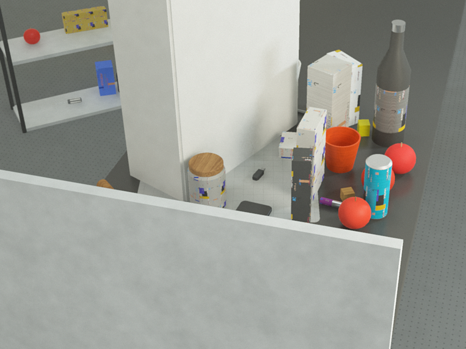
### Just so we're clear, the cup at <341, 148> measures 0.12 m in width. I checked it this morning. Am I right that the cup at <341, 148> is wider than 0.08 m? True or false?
true

